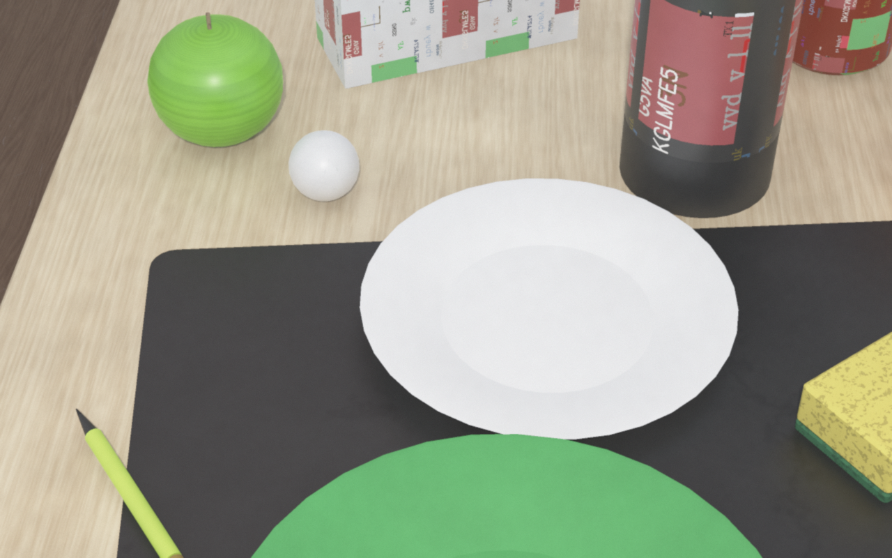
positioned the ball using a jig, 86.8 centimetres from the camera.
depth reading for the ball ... 86.8 centimetres.
